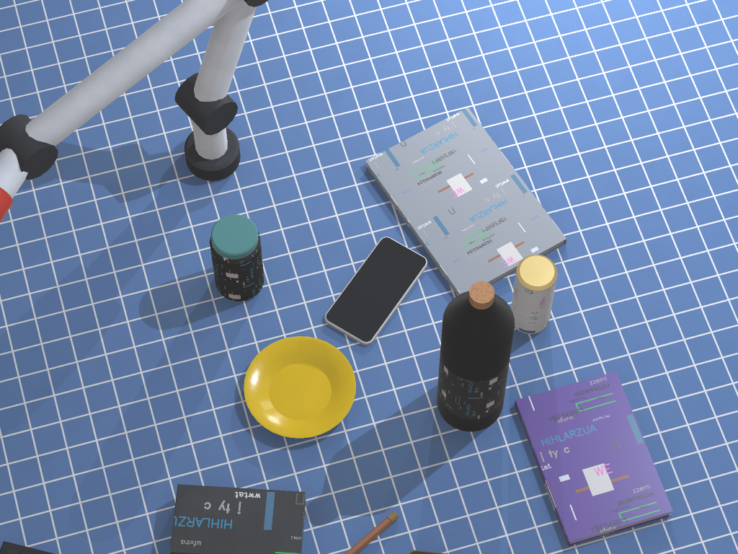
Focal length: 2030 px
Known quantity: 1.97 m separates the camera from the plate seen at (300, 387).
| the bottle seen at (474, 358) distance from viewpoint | 1.81 m. |
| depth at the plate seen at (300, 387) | 1.97 m. |
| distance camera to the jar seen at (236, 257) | 1.94 m. |
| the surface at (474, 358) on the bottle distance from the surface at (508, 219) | 0.28 m. |
